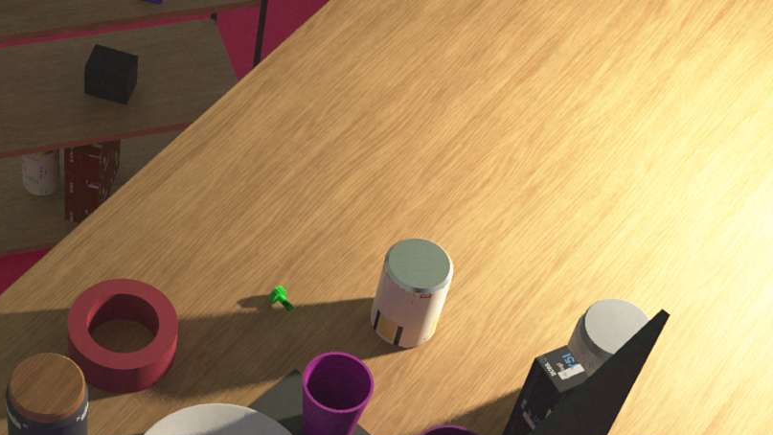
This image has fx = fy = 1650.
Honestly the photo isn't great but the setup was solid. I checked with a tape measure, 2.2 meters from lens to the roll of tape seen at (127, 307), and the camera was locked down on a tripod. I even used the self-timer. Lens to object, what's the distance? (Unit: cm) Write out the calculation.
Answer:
Depth = 220.0 cm (your figure)
There's nothing to calculate: the depth is 220.0 cm.
